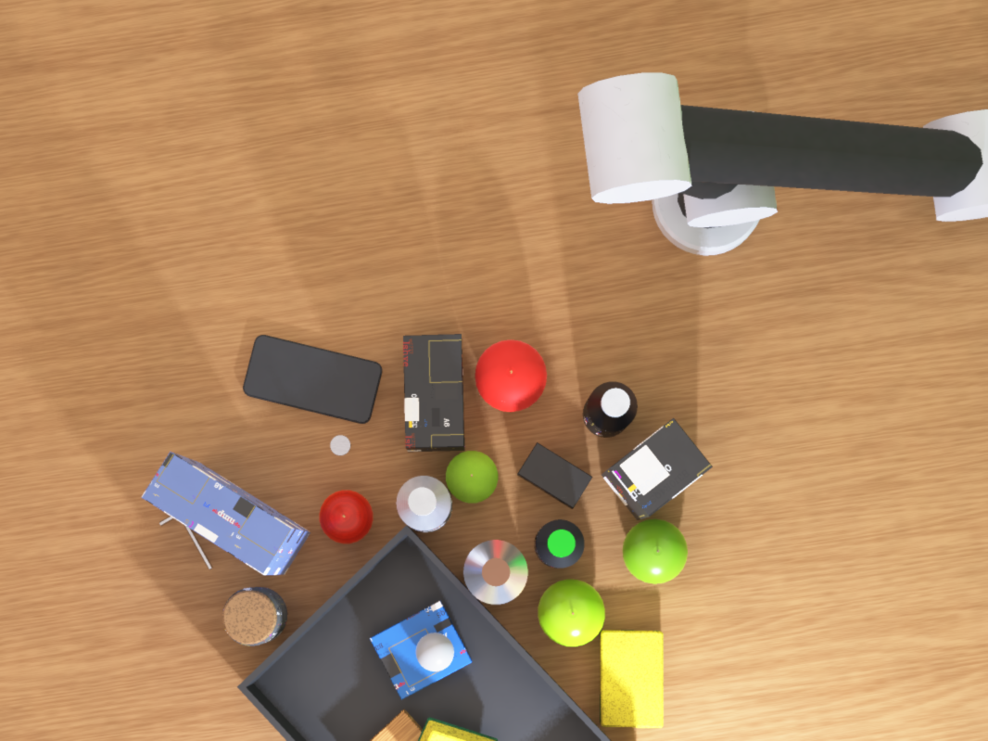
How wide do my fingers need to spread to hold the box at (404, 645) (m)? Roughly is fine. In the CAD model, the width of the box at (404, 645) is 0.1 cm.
It looks closer to 0.1 meters, so I'd double-check that 0.1 cm.
